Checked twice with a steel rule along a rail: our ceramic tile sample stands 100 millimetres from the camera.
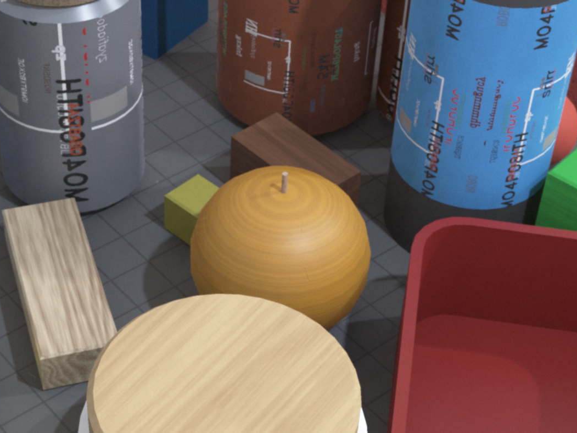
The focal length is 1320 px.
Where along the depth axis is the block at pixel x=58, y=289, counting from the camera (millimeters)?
590
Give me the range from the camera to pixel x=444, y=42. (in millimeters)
567
